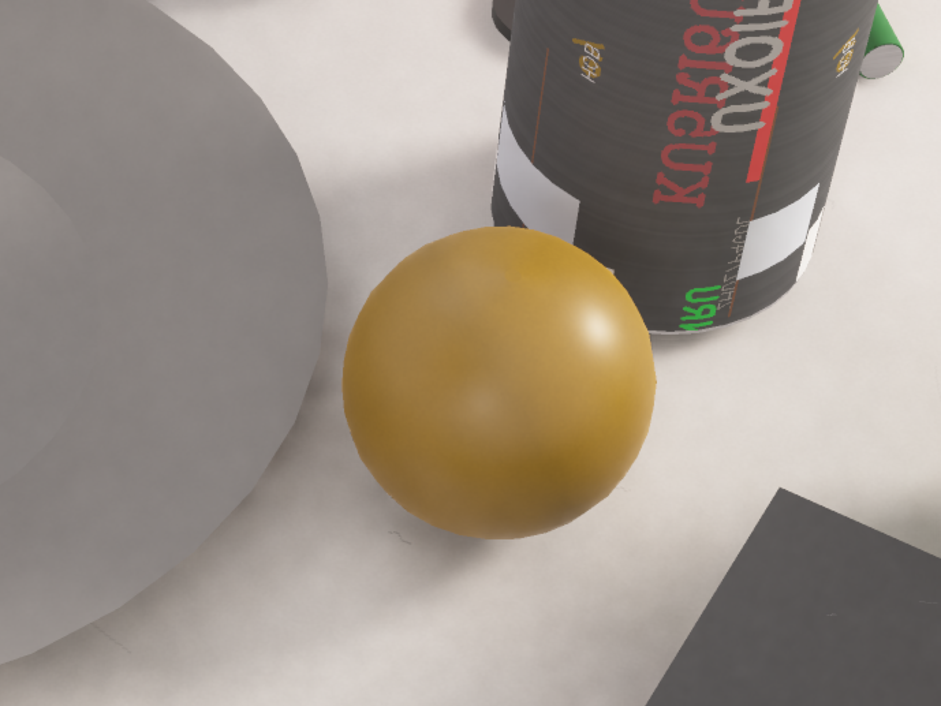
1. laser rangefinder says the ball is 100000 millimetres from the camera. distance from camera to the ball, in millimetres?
About 476 millimetres, going by the photo. Is 100000 millimetres a typo?
